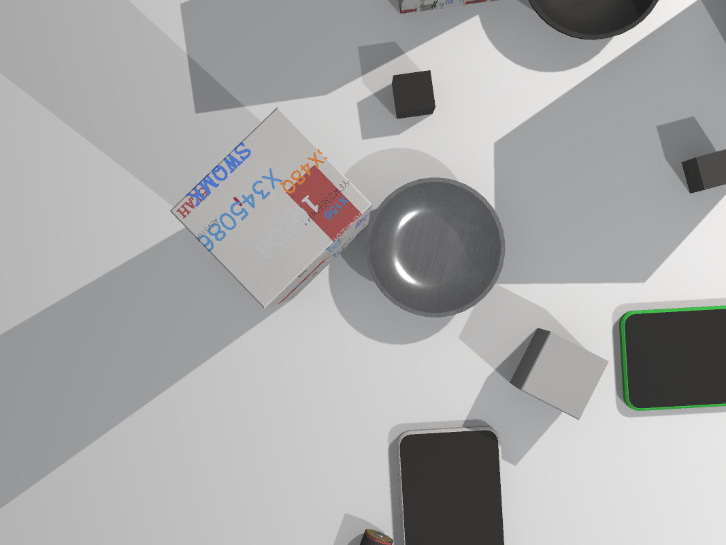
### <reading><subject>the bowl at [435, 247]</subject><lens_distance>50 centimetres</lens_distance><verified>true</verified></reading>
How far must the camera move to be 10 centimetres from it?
That comes to 40 centimetres.

